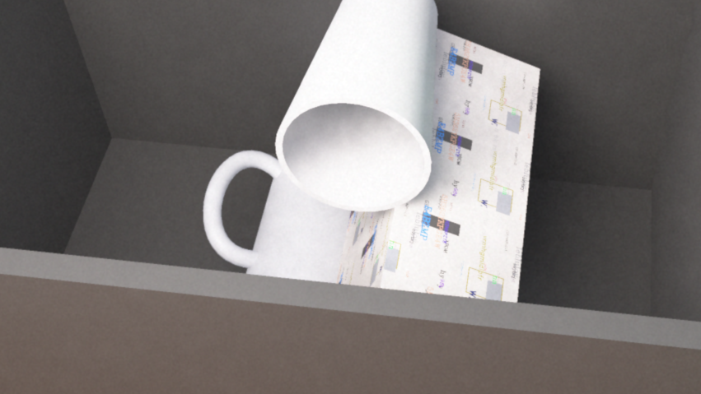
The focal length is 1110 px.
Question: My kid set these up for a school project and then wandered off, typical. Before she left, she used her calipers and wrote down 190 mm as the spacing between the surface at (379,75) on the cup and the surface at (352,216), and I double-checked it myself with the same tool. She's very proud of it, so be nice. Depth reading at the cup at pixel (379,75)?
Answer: 670 mm.

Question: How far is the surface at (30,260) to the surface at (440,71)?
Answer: 329 mm.

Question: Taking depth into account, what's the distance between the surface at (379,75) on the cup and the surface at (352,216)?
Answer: 190 mm.

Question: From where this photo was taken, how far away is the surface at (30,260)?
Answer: 577 mm.

